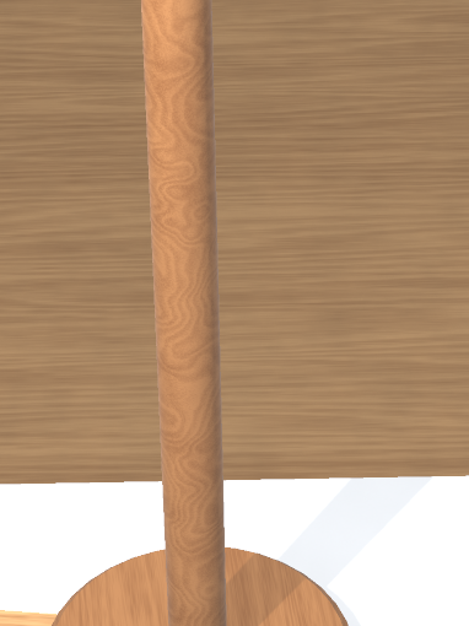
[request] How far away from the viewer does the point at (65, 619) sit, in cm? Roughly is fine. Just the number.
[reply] 95
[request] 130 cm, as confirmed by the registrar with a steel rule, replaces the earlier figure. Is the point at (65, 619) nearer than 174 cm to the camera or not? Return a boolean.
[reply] true
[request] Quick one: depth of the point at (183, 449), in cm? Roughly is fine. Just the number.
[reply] 118
